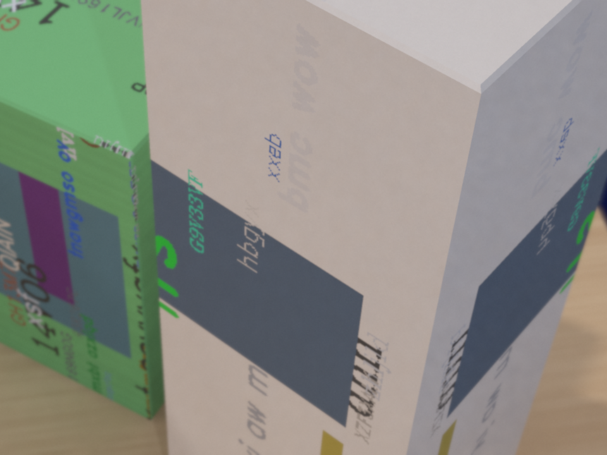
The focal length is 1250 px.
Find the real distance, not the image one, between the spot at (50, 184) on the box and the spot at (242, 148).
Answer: 9.3 cm
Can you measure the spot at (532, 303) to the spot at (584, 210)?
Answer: 2.4 cm
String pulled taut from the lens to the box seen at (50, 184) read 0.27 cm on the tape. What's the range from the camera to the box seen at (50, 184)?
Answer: I think there's been a mix-up: it looks like 30.9 cm, not 0.27 cm.
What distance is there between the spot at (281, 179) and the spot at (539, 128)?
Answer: 4.7 cm
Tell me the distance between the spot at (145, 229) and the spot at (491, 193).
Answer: 11.9 cm
